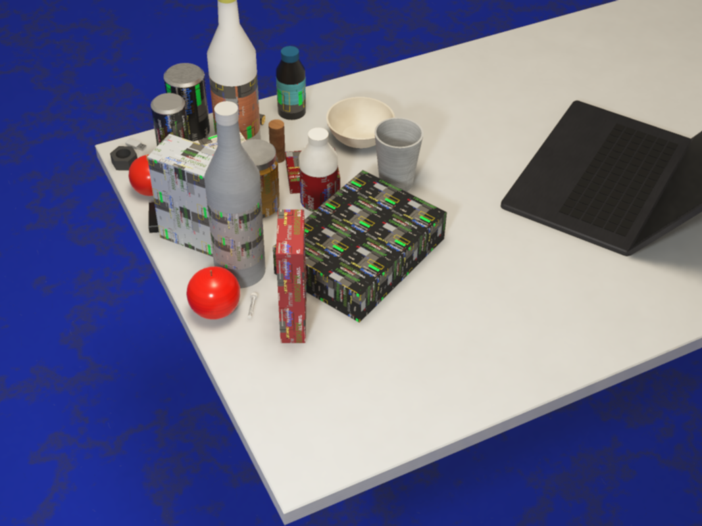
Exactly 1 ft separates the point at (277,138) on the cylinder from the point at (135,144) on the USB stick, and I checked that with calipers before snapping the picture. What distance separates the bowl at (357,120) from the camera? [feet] 7.4 ft.
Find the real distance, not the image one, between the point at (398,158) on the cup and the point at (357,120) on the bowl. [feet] I get 0.8 ft.
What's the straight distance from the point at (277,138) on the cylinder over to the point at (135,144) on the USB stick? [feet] Straight line: 1 ft.
